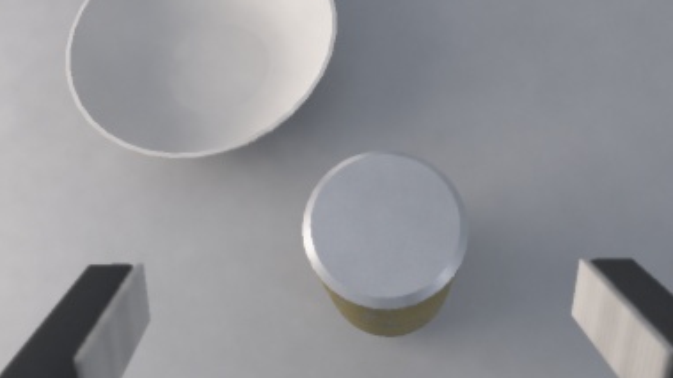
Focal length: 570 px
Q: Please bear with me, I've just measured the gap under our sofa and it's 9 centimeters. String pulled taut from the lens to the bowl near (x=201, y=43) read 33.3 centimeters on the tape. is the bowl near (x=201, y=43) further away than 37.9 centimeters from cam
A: no
